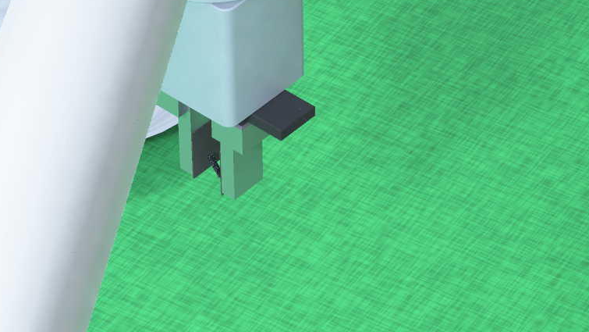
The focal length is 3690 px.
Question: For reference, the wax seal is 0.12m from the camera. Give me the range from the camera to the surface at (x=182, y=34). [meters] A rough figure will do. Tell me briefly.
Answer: 1.5m from the camera.

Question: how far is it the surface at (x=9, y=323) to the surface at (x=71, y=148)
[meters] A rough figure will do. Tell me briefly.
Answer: About 0.09m.

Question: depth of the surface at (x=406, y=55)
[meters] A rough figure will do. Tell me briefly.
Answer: 1.89m.

